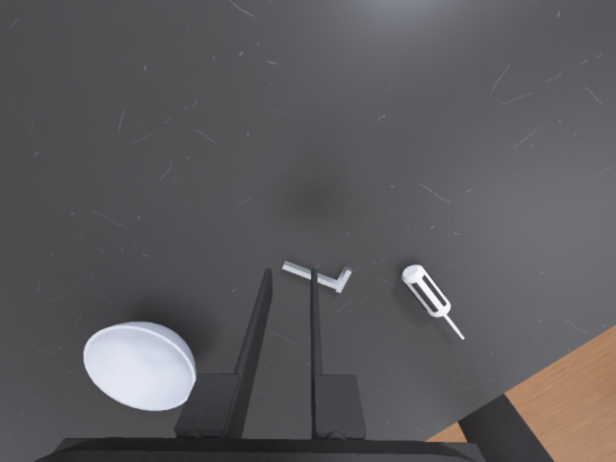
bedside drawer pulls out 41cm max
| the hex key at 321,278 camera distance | 22.5cm. |
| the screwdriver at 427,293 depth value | 21cm. |
